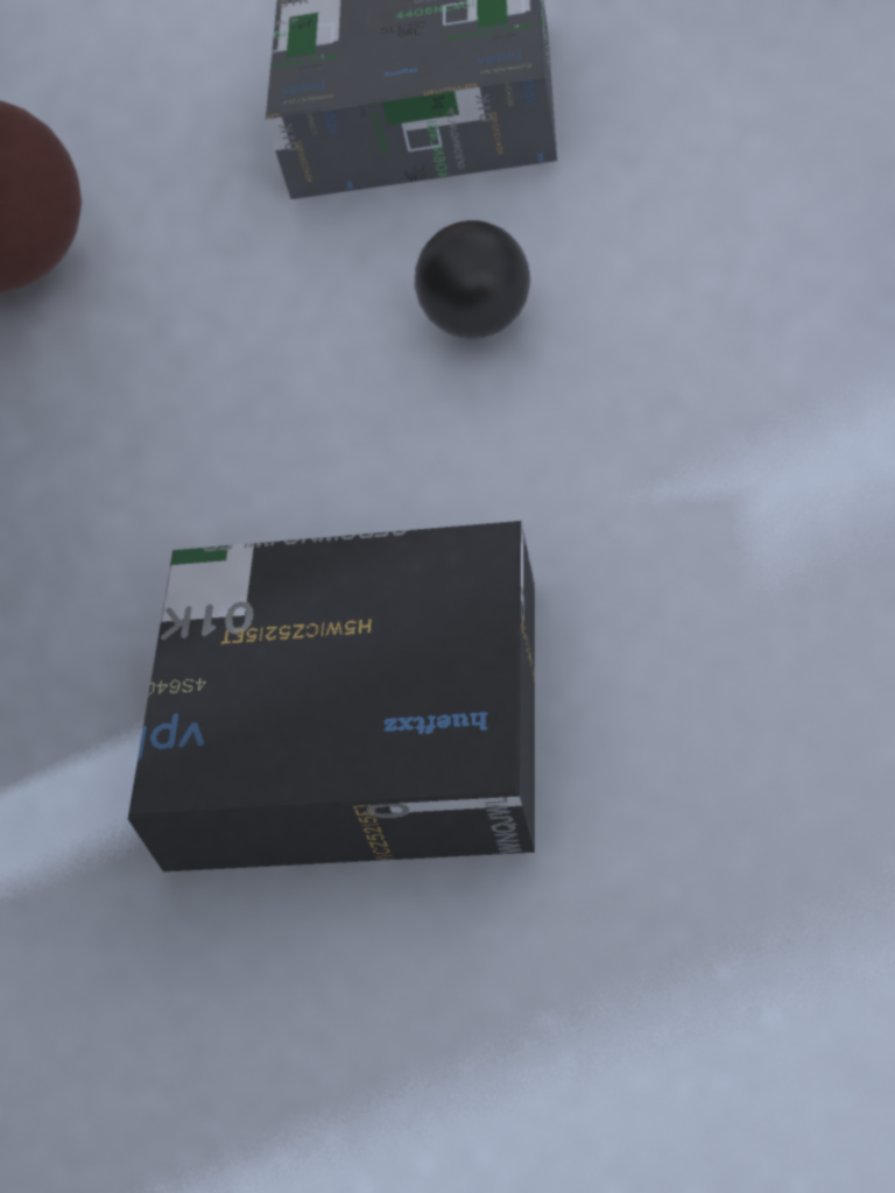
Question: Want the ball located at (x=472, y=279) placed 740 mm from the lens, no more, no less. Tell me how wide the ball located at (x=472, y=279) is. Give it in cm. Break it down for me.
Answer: Distance from the camera ≈ 43.7 cm
Edges: (415, 279), (529, 279)
Size in pixels = 529 − 415 = 114 px
Focal length ≈ 1640 px
Physical size = distance from the camera × size in pixels ÷ focal length = 43.7 × 114 ÷ 1640 = 3.0 cm
